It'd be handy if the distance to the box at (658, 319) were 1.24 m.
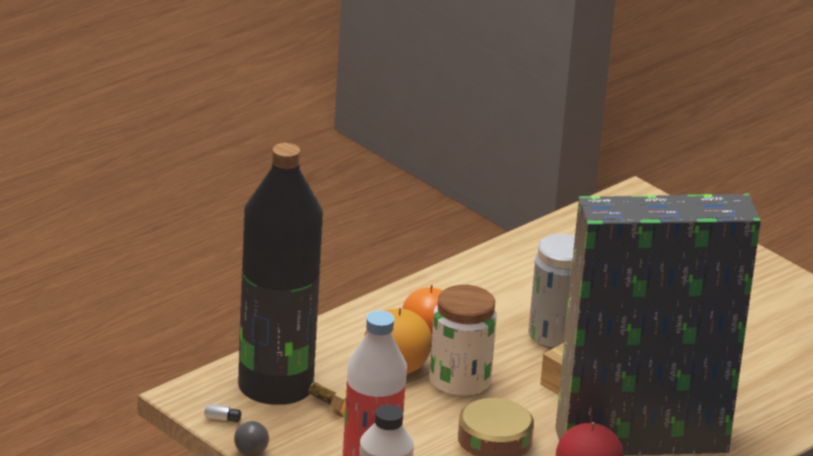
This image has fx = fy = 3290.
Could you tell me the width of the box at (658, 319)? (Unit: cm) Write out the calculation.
Depth: about 363.0 cm
Edge pixels: (566, 313), (744, 331)
Apparent size = sqrt((744 - 566)^2 + (331 - 313)^2) = 179 px
Real size = depth * apparent size / focal length = 363.0 * 179 / 3290 = 19.7 cm
